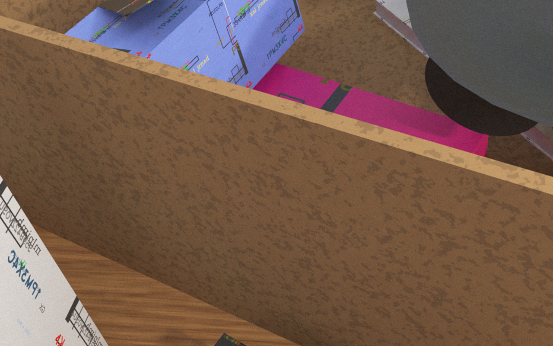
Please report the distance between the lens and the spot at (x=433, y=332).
29.7 centimetres

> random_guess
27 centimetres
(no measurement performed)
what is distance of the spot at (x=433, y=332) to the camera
29.7 centimetres

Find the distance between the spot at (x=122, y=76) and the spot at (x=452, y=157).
12.9 centimetres

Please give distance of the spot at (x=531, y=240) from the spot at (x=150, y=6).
25 centimetres

